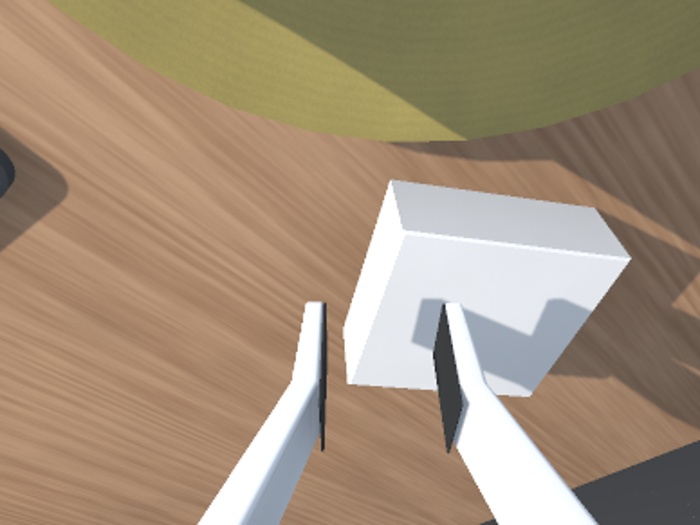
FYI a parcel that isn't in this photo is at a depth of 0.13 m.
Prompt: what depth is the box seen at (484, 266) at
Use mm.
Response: 161 millimeters

